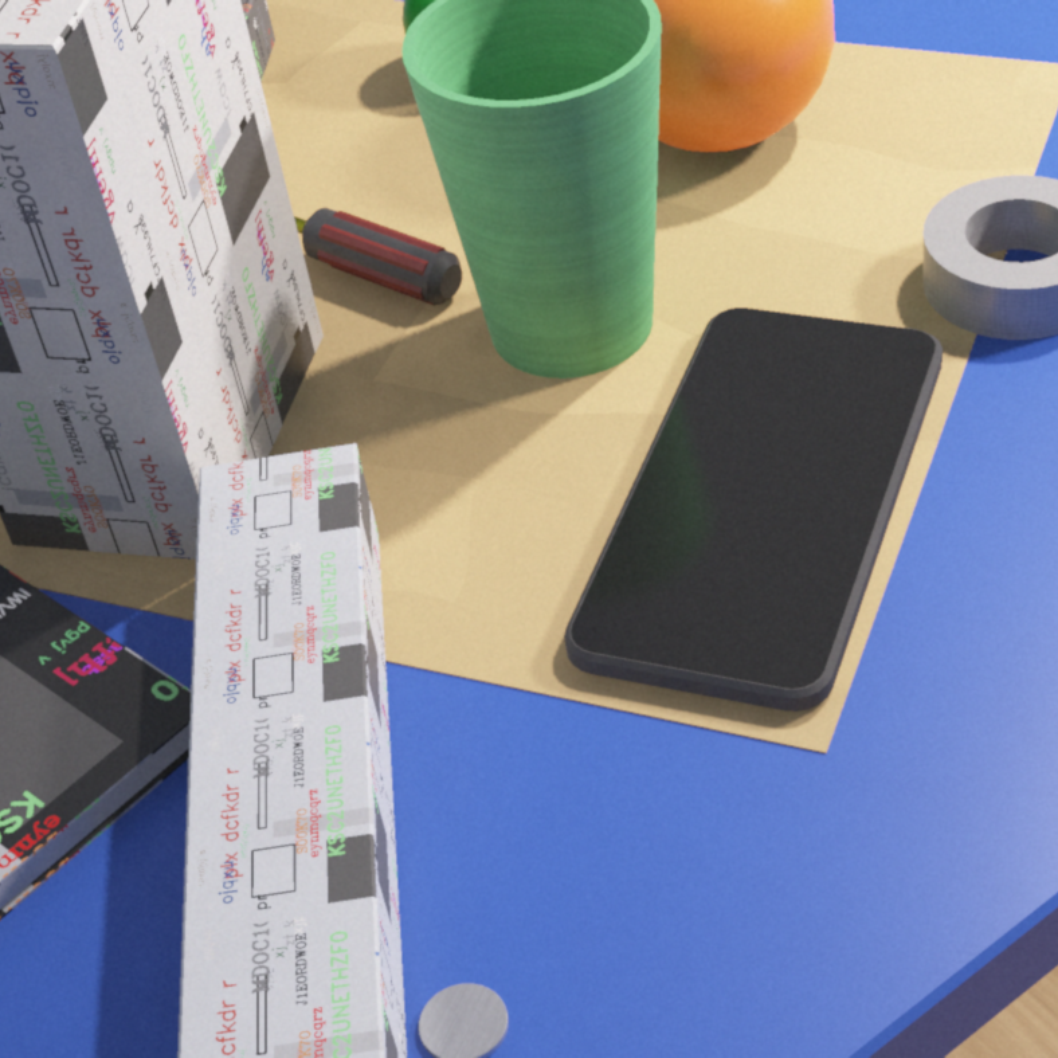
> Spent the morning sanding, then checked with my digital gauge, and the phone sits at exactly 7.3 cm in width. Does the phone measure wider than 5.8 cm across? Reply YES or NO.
YES.
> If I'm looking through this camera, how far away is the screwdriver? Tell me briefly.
66.4 cm from the camera.
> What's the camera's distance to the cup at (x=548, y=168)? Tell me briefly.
Depth: 57.3 cm.
